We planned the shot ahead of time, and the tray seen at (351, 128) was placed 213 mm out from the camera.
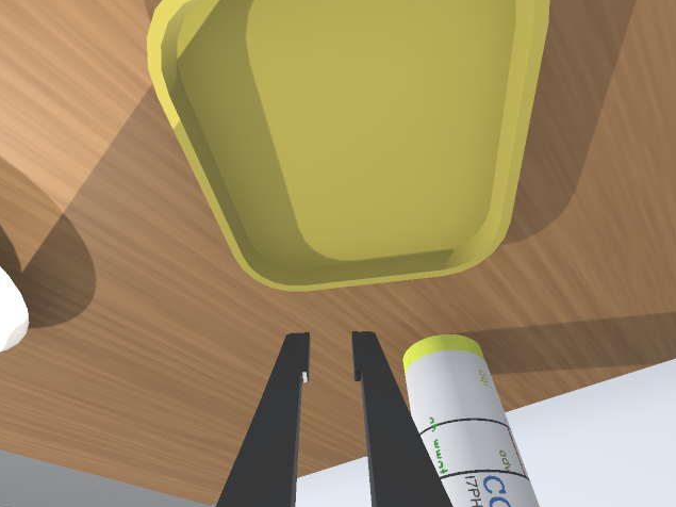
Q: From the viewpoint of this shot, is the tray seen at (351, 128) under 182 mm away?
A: Nope
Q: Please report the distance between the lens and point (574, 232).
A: The camera is 268 mm from point (574, 232).
